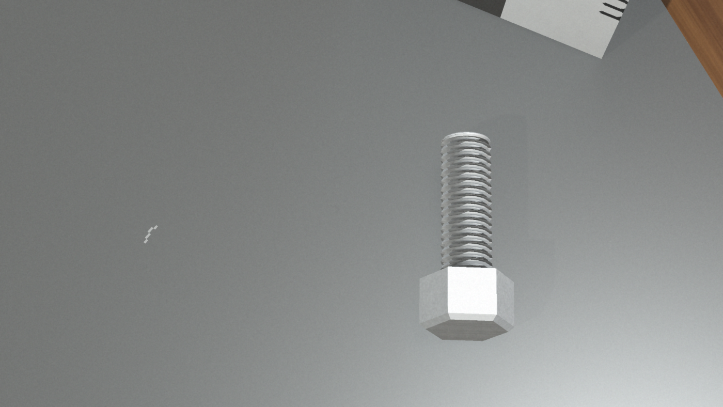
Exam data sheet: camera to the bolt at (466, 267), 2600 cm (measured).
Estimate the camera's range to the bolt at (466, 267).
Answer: About 55 cm, going by the photo. Is 2600 cm a typo?
